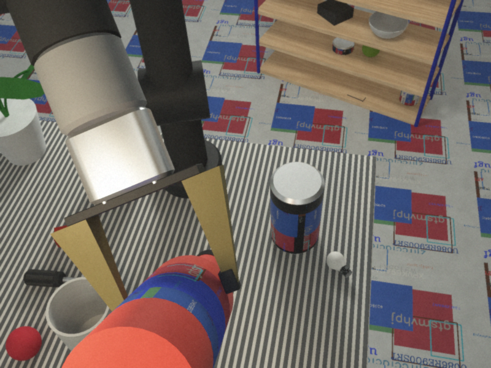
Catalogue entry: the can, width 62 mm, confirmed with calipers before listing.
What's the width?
62 mm

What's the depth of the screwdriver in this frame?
653 mm

